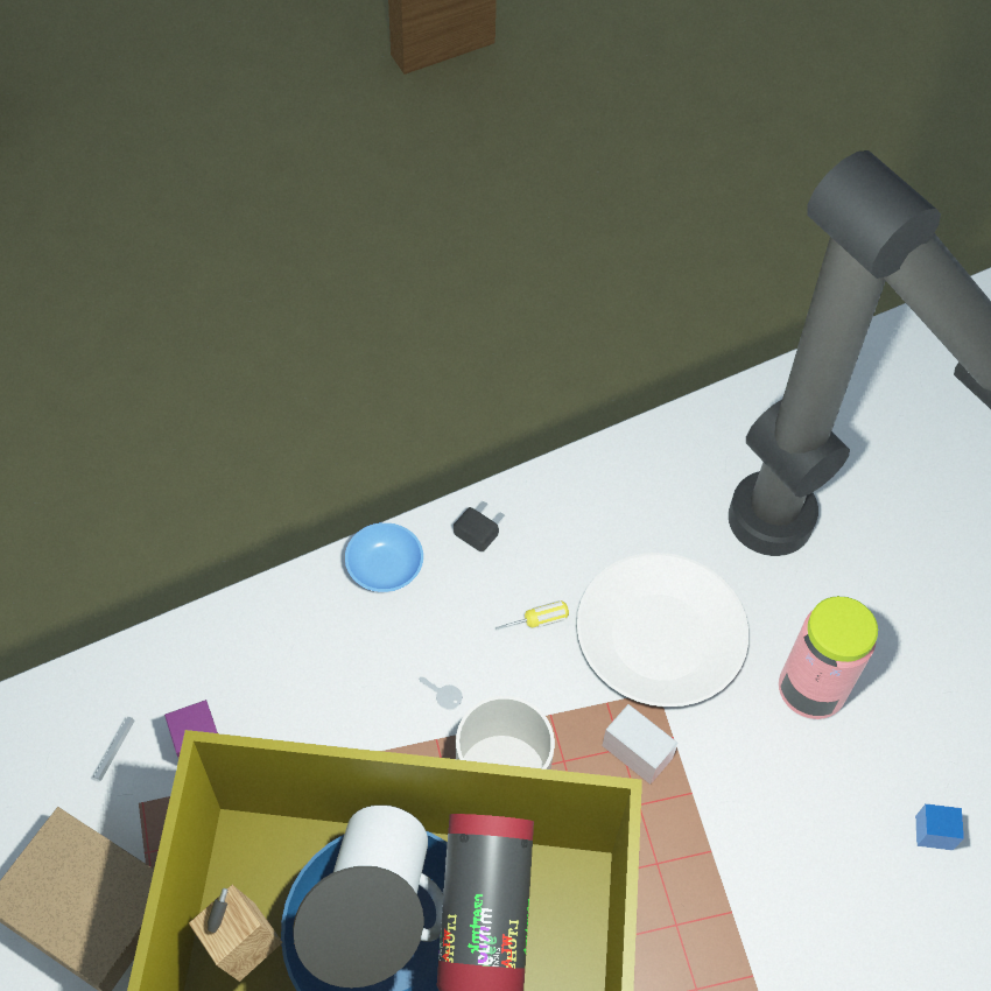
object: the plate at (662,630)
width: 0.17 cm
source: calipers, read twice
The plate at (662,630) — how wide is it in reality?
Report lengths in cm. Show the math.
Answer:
0.17 cm can't be right, so I'll go by the picture.
Distance from the camera: about 141.1 cm
Opposite edges: (577, 629), (747, 629)
Size in pixels = 747 - 577 = 170 px
Focal length: about 1440 px
Actual size = distance from the camera * size in pixels / focal length = 141.1 * 170 / 1440 = 16.7 cm
